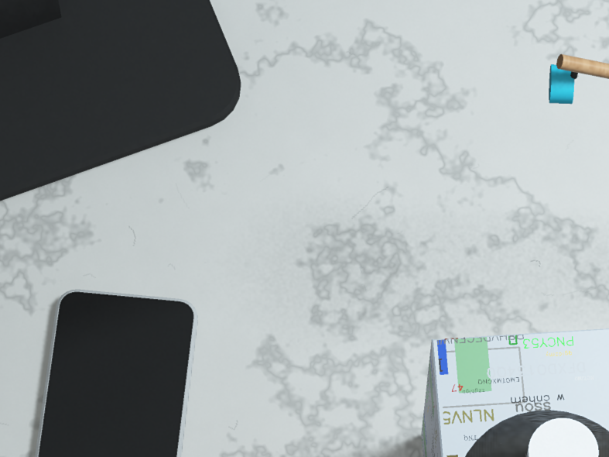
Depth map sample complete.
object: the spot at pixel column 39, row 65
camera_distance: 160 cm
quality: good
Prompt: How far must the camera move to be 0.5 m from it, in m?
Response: 1.1

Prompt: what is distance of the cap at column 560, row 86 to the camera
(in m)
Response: 1.36

